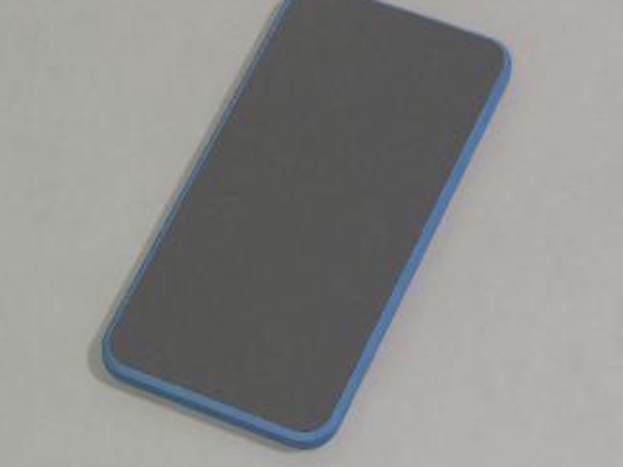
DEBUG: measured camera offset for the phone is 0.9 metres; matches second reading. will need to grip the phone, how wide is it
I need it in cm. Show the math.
Distance ≈ 90.0 cm (from the question)
Endpoints: (201, 157), (418, 265)
Span in pixels = √((418 − 201)² + (265 − 157)²) = 242 px
Focal length ≈ 3080 px
True span = distance × span in pixels / focal length = 90.0 × 242 / 3080 = 7.1 cm
